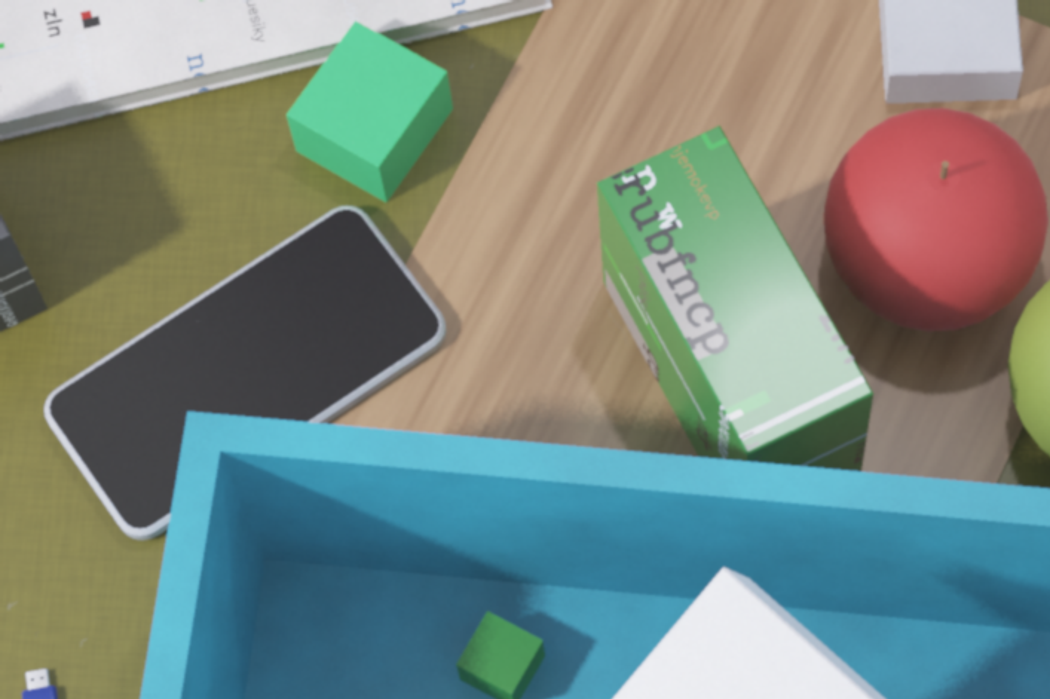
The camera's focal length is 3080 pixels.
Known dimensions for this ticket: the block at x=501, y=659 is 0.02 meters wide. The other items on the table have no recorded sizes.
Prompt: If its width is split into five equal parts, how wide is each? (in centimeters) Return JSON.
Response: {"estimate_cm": 0.4}

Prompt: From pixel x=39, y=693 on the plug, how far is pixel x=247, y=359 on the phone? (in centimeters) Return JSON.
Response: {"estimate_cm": 11.5}

